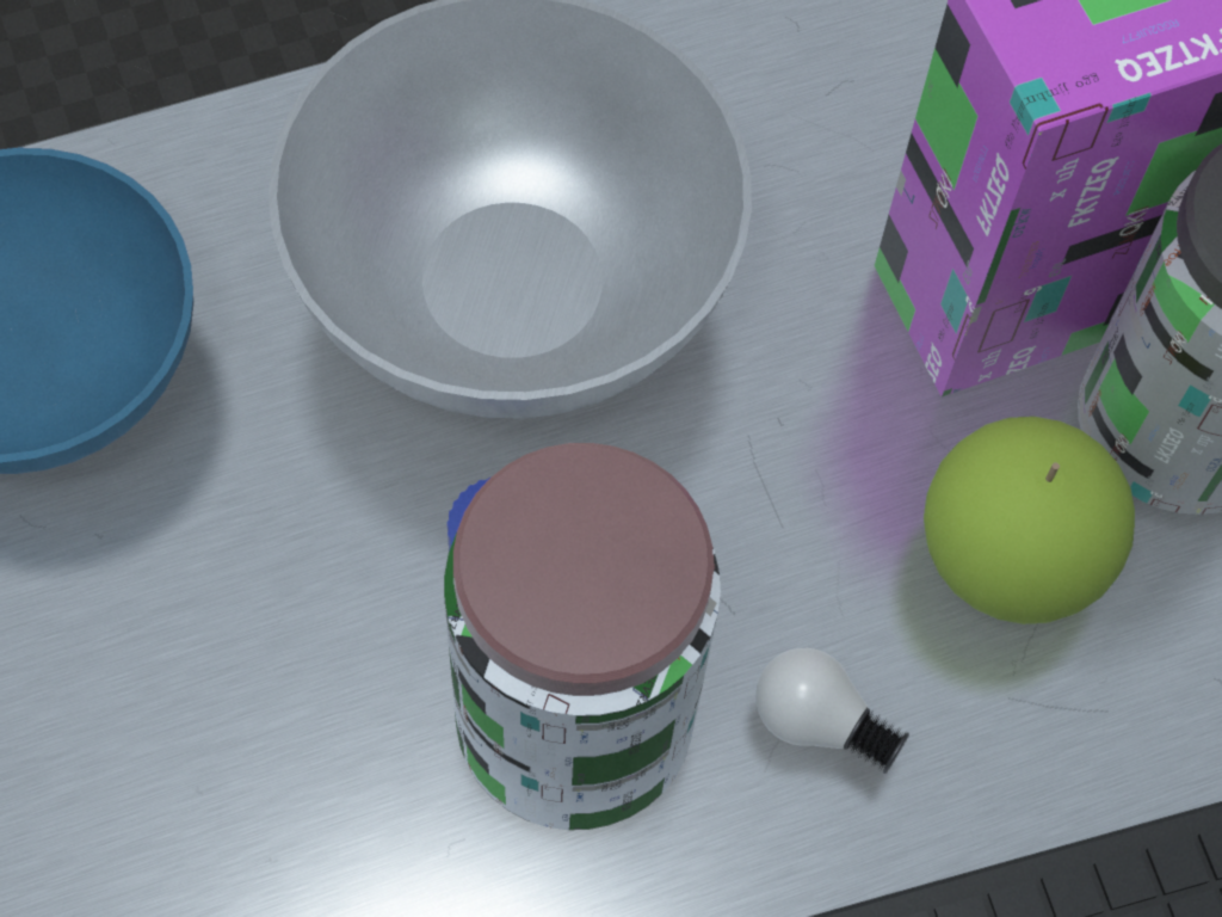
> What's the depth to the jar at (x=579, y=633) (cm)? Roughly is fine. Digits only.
62
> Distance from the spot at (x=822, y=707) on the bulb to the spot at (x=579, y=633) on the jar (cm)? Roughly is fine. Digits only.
14
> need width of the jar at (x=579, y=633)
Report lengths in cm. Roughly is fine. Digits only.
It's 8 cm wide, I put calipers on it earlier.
8
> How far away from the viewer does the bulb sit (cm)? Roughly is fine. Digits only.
75
